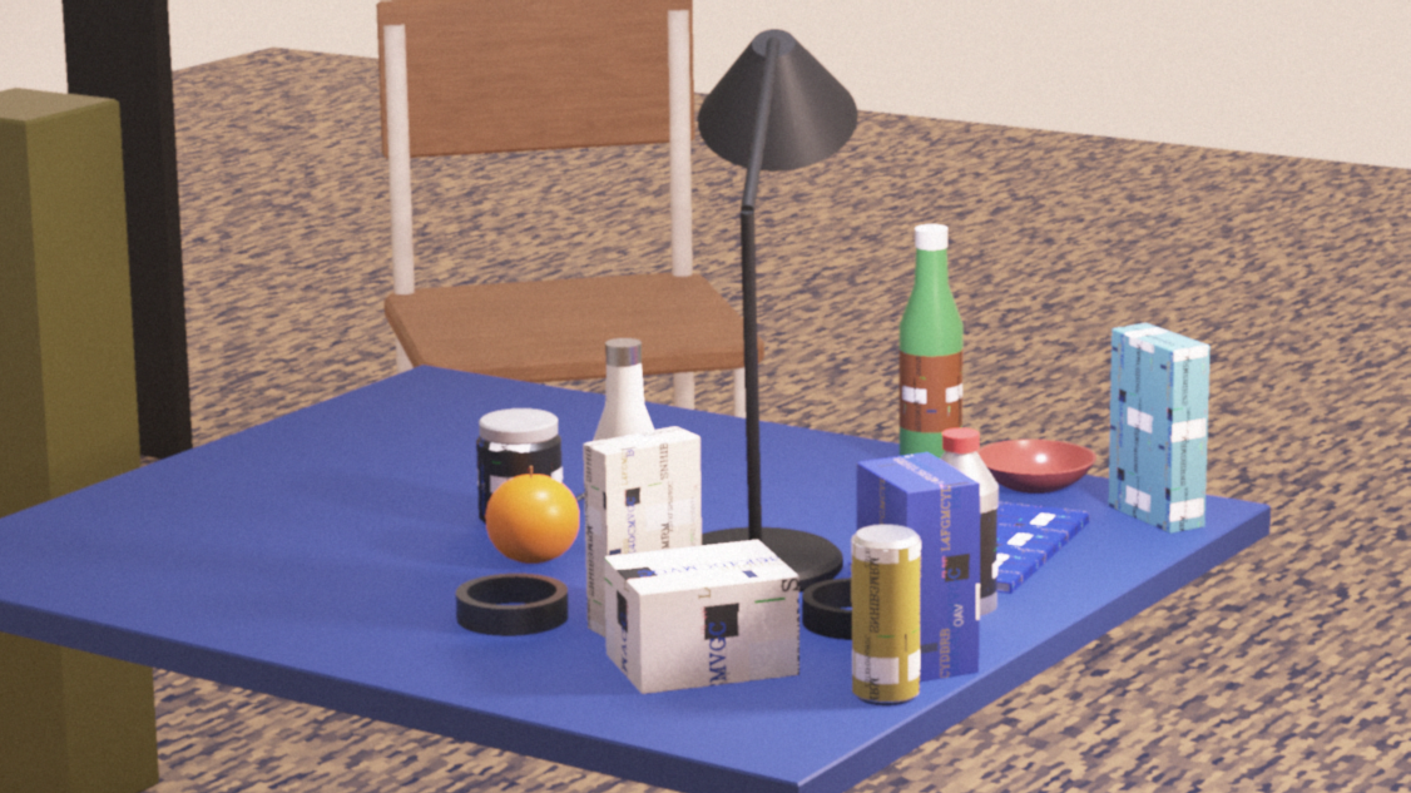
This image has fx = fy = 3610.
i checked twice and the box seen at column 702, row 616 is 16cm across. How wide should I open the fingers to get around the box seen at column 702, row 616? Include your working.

Actual span = 16.0 cm (your figure)
There's nothing to calculate: the width is 16.0 cm.
